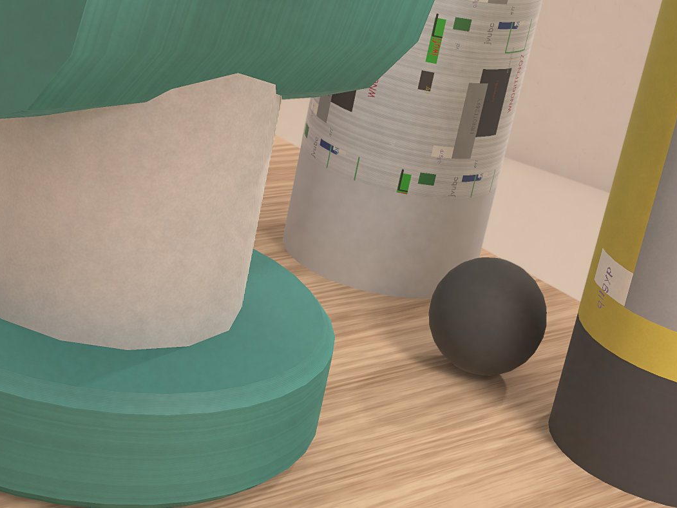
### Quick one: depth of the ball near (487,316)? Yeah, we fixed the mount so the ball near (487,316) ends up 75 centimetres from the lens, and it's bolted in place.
75 centimetres

